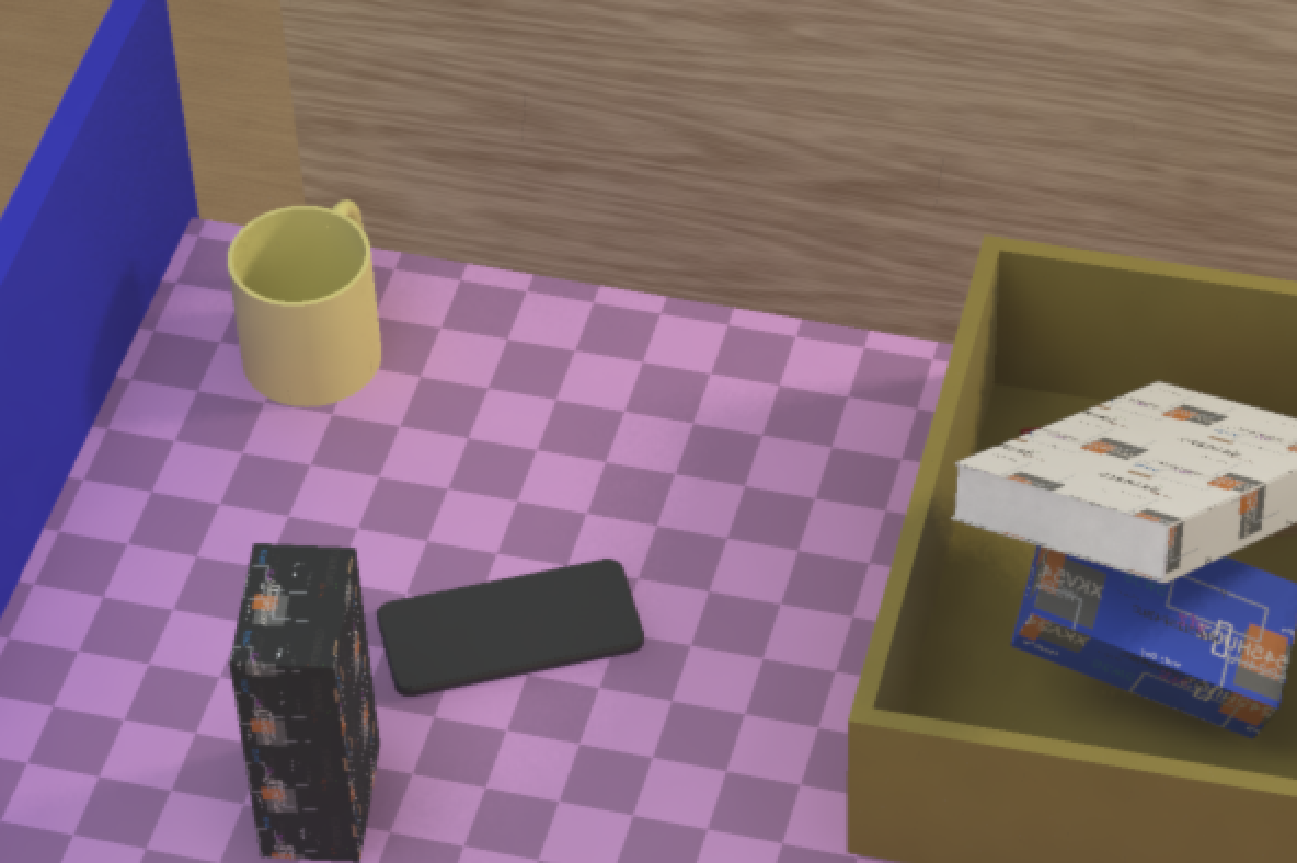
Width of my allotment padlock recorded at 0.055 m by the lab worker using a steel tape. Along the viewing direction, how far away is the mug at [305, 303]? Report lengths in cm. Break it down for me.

Physical span ≈ 8.8 cm
Edge pixels: (235, 316), (373, 296)
Span in the image = √((373 - 235)² + (316 - 296)²) = 139 px
Focal length ≈ 4360 px
Distance = focal length · physical span / span in the image = 4360 · 8.8 / 139 = 276.0 cm
